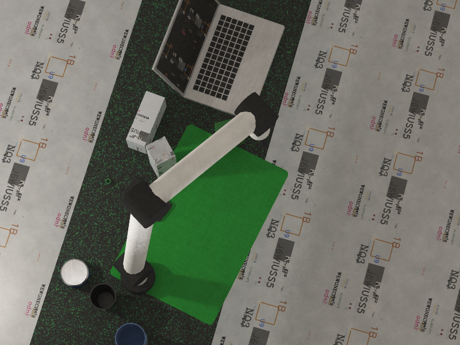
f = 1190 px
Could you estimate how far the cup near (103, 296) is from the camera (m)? 3.55 m.
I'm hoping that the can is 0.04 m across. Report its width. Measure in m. 0.09 m.
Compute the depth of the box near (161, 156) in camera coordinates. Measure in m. 3.45 m.
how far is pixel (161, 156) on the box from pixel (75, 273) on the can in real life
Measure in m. 0.45 m.
